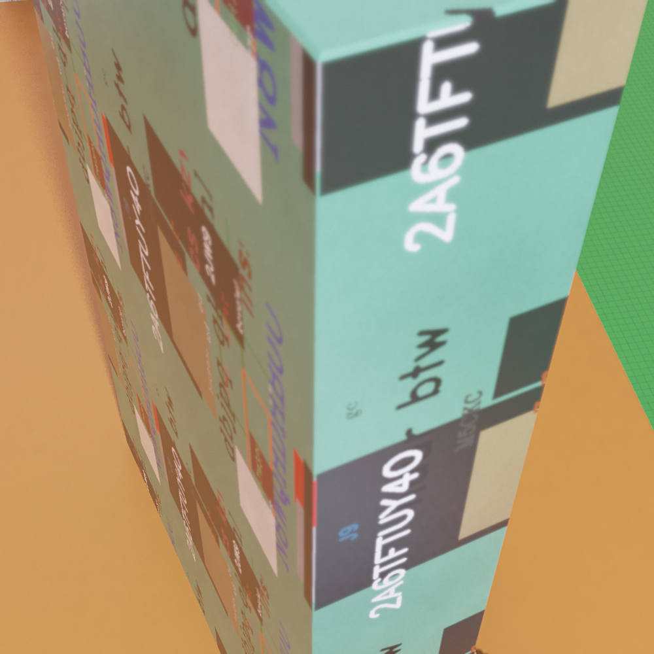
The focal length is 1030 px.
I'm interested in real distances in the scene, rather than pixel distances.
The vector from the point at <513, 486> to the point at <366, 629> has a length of 2 inches.
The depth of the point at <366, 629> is 9.5 inches.
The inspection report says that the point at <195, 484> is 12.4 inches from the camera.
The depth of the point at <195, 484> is 12.4 inches.
